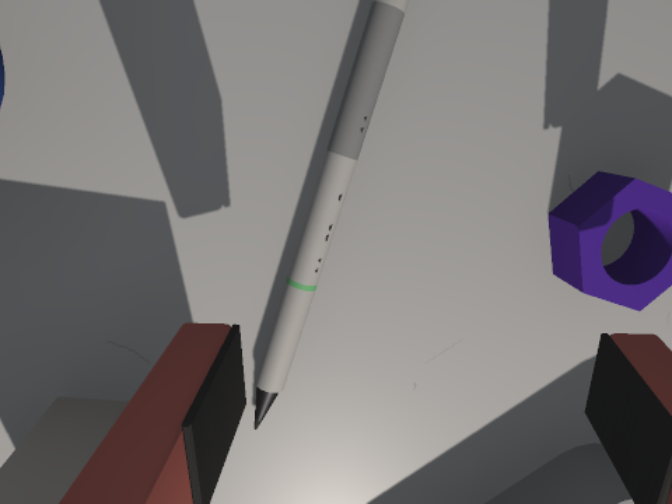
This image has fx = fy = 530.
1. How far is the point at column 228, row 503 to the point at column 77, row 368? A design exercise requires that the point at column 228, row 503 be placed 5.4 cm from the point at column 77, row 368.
6 cm
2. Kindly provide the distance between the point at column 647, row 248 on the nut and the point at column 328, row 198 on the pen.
9.2 cm
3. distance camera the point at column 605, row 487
15 cm
